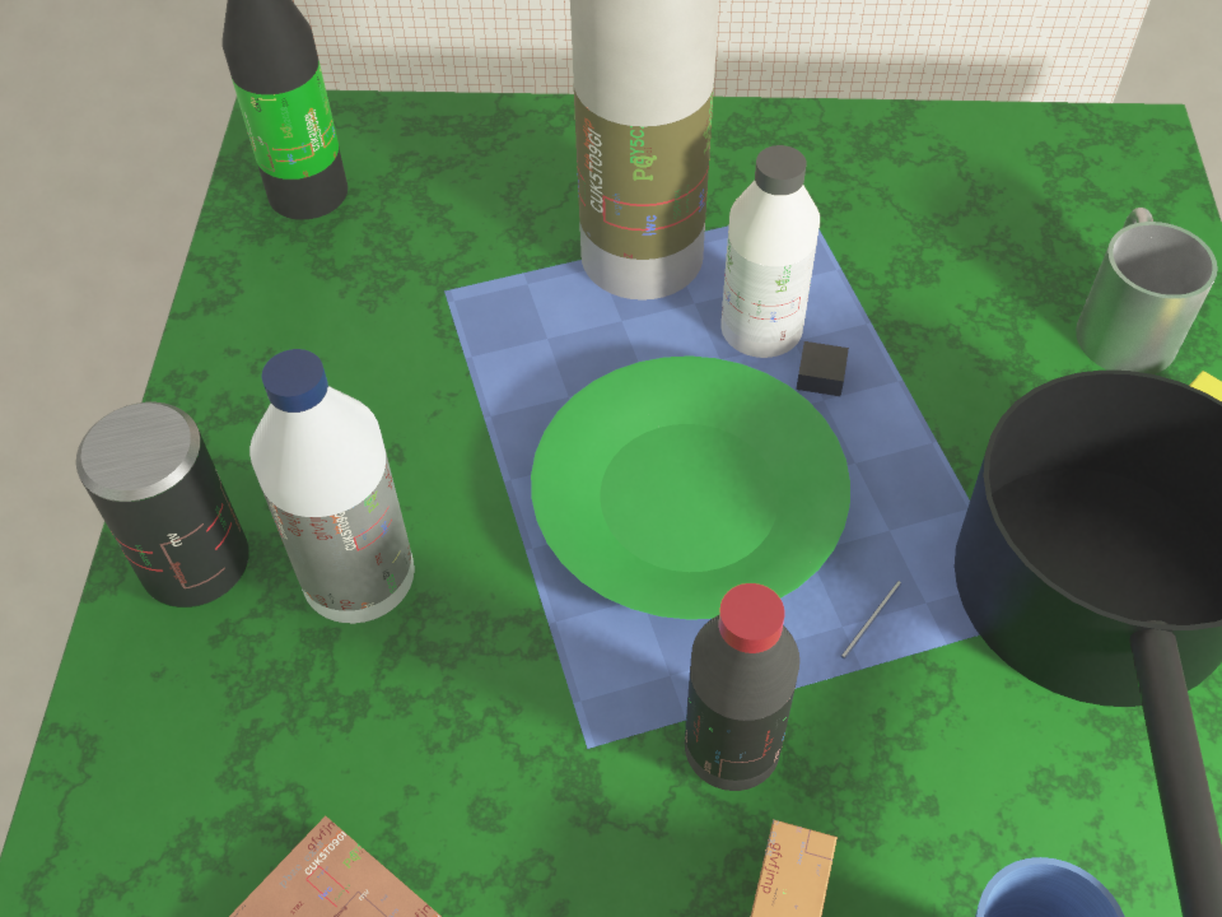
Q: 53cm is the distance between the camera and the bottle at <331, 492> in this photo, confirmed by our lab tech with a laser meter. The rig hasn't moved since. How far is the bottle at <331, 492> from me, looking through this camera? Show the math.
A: Depth = 53.0 cm, as given
So the depth is 53.0 cm.
